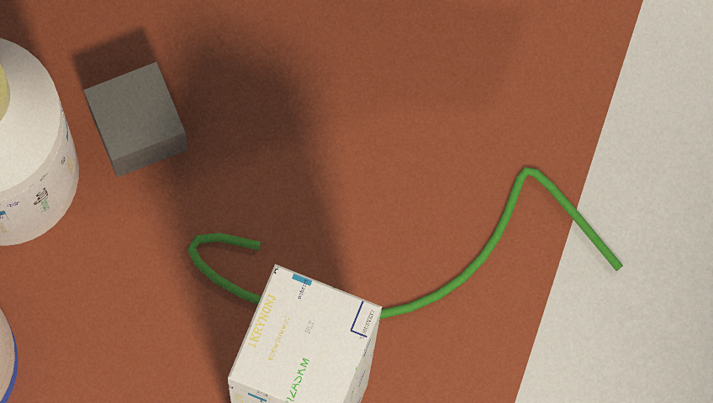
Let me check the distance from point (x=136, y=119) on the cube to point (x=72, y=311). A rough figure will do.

8 cm

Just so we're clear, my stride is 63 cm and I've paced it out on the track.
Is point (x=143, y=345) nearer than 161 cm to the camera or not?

yes

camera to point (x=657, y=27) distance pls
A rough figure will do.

116 cm

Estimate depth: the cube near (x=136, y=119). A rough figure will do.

112 cm

